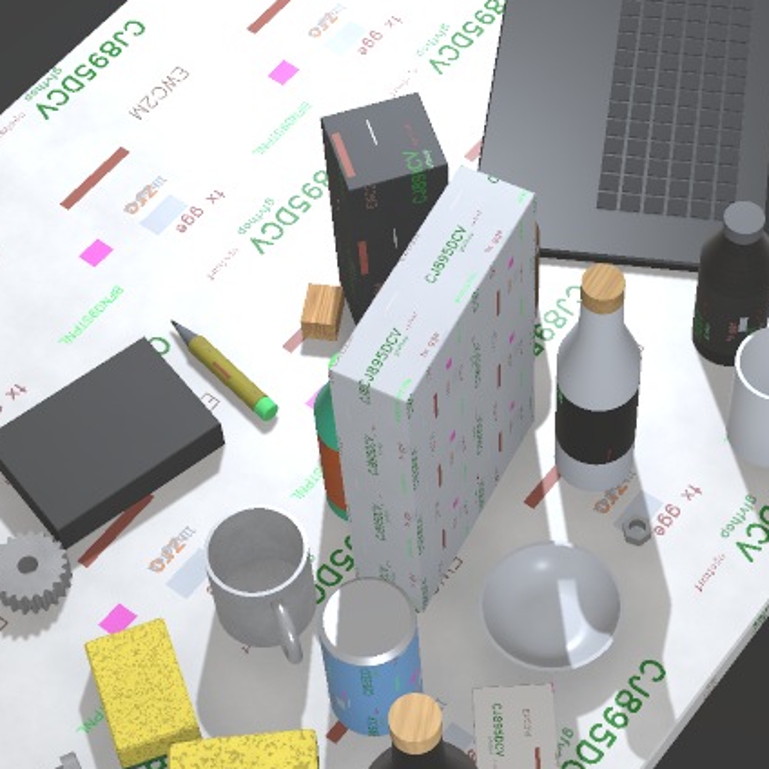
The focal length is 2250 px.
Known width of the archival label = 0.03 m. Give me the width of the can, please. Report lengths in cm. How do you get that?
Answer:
Depth ≈ 149.2 cm
Opposite edges: (323, 661), (418, 651)
Size in the image = √((418 − 323)² + (661 − 651)²) = 96 px
Real size = depth × size in the image ÷ focal length = 149.2 × 96 ÷ 2250 = 6.4 cm
